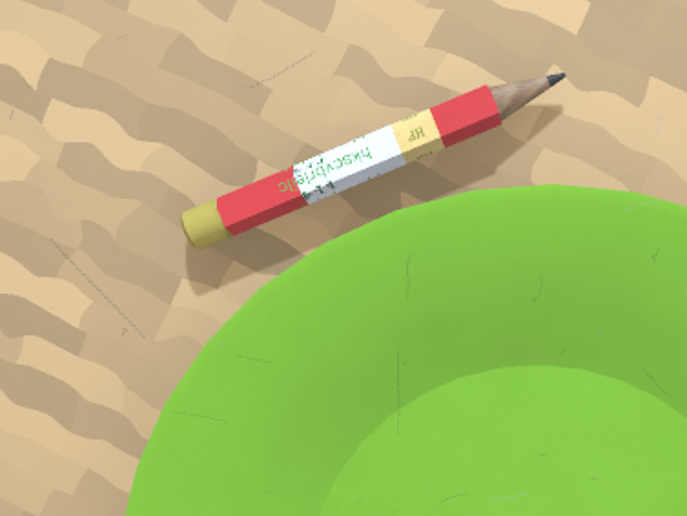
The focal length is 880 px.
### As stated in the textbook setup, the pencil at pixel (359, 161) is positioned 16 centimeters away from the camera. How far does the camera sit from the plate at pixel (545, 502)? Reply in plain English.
The distance between the lens and the plate at pixel (545, 502) is 16.4 centimeters.

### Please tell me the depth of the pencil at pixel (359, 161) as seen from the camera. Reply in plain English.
Seen from the camera, the pencil at pixel (359, 161) lies at a depth of 16 centimeters.

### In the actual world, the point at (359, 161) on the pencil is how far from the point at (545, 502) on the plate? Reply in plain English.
The point at (359, 161) on the pencil and the point at (545, 502) on the plate are 7.4 centimeters apart.

